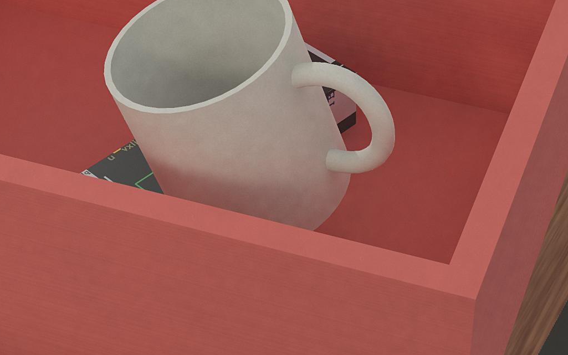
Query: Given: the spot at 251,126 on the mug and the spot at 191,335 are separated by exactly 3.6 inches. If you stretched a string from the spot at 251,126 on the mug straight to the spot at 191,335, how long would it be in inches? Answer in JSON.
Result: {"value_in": 3.6}
